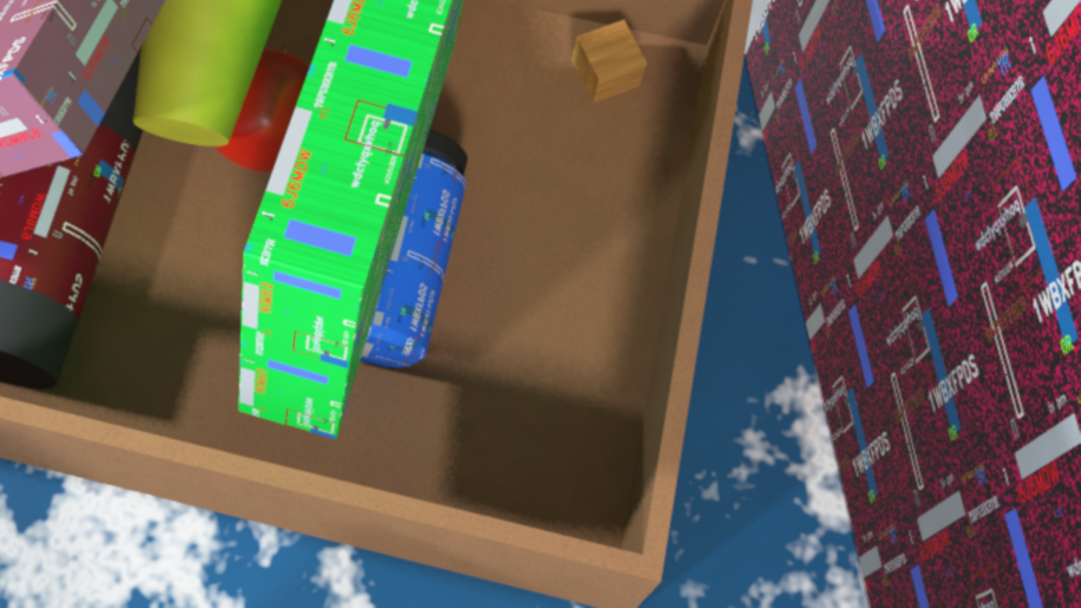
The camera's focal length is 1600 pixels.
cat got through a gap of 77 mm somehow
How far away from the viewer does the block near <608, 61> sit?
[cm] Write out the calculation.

Real size ≈ 4.4 cm
Edges: (577, 72), (638, 49)
Size in the image = √((638 − 577)² + (72 − 49)²) = 65 px
Depth = focal length × real size ÷ size in the image = 1600 × 4.4 ÷ 65 = 108.3 cm
